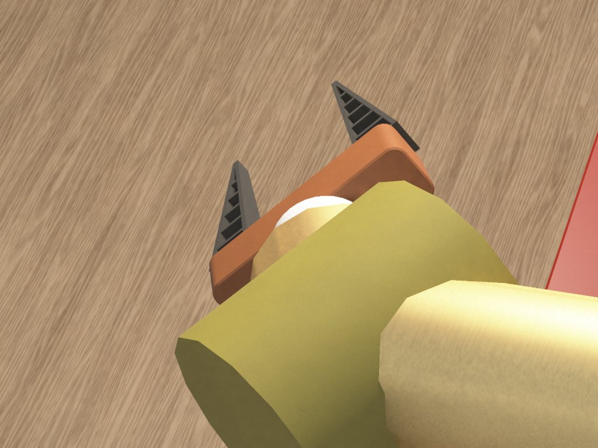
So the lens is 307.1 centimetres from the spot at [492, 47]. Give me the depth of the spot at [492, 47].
307.1 centimetres.
